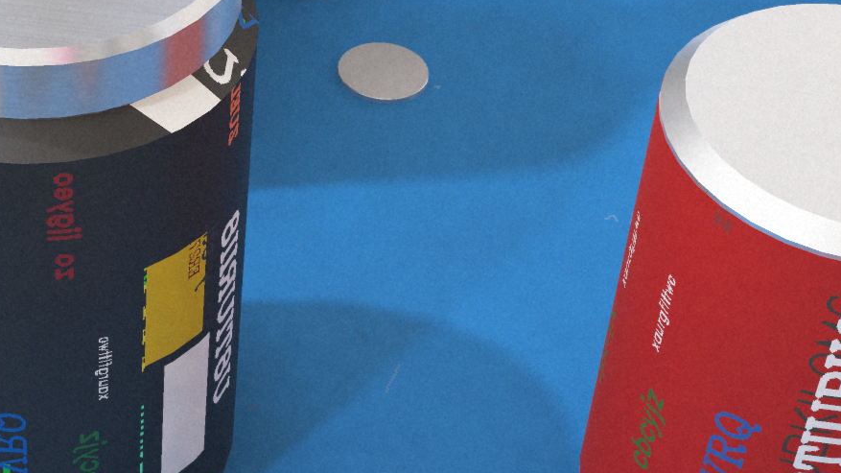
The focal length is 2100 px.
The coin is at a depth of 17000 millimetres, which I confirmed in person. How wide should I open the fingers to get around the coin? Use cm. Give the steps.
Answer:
17000 millimetres can't be right, so I'll go by the picture.
Distance from the camera ≈ 55.6 cm
Opposite edges: (337, 73), (428, 73)
Apparent span = 428 - 337 = 91 px
Physical span = distance from the camera · apparent span / focal length = 55.6 · 91 / 2100 = 2.4 cm
